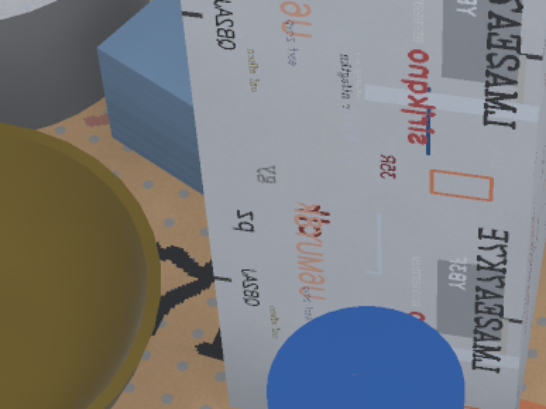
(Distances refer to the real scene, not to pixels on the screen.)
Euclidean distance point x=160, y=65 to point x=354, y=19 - 5.2 inches
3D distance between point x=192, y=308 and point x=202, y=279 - 0.3 inches
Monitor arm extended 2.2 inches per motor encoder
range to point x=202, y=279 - 18 inches
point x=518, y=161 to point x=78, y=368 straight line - 5.1 inches
